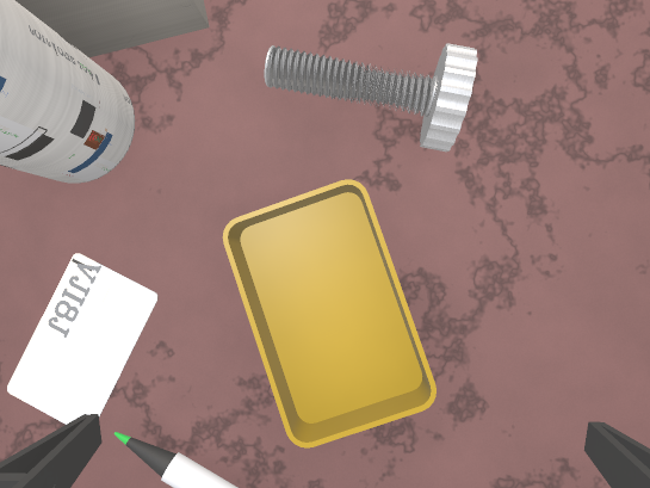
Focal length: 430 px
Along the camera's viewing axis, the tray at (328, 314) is 0.226 m out.
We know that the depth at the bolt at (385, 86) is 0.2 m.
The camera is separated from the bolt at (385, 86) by 0.2 m.
